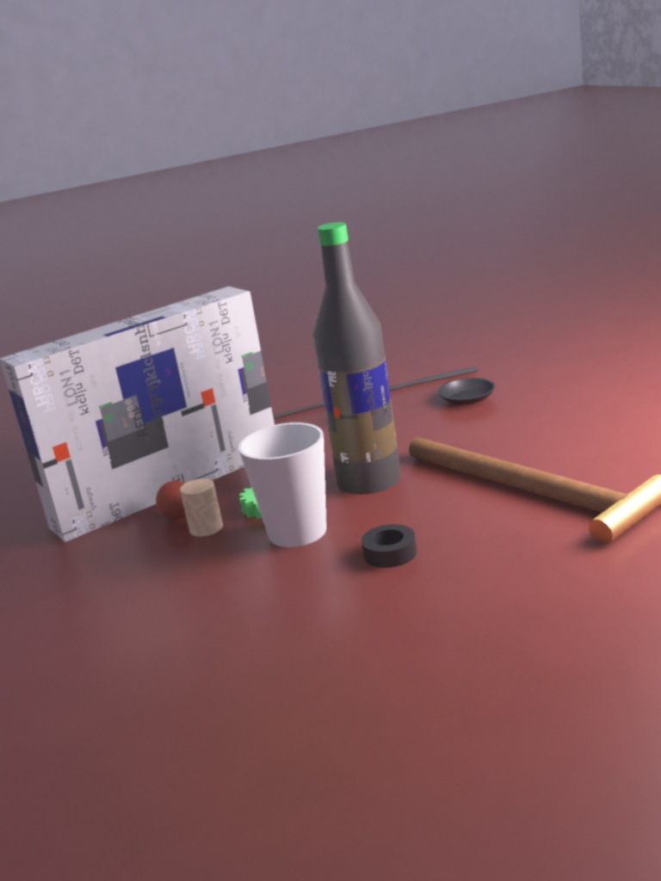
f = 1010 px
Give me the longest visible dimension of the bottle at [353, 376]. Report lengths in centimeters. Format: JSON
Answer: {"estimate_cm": 30.5}
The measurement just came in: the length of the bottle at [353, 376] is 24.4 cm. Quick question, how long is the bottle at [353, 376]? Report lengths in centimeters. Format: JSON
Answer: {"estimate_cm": 24.4}
